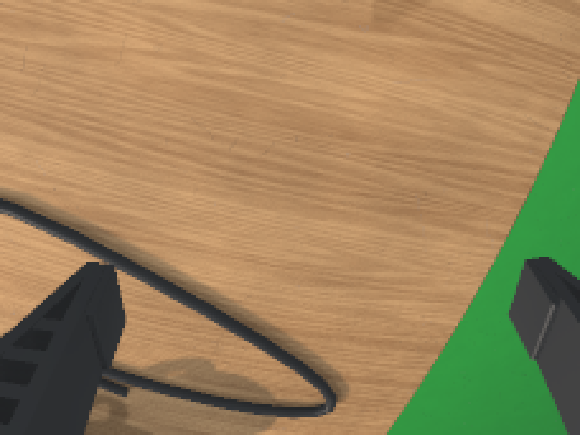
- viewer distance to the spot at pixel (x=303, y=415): 295mm
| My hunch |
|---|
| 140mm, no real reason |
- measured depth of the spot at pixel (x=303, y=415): 295mm
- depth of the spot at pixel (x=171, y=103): 195mm
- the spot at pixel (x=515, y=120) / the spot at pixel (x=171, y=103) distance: 139mm
